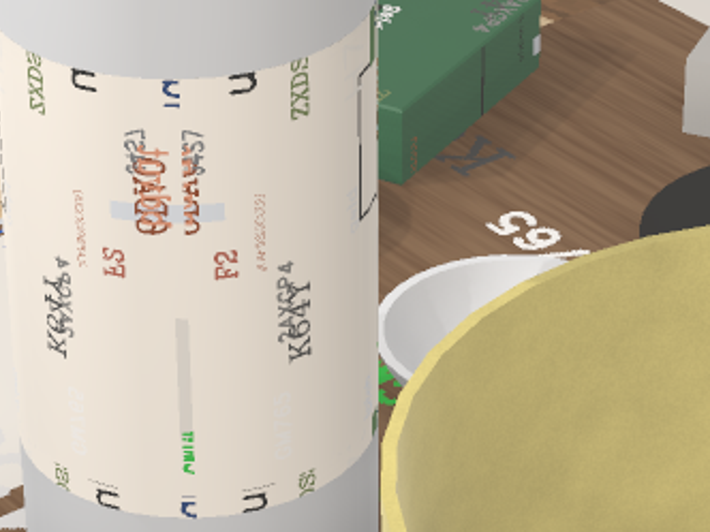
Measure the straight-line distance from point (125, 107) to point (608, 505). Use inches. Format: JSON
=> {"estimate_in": 5.7}
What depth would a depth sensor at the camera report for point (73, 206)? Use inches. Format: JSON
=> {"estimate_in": 26.8}
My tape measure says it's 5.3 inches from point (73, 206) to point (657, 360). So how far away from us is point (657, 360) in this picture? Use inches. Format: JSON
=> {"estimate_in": 27}
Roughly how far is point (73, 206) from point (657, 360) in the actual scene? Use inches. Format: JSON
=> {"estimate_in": 5.3}
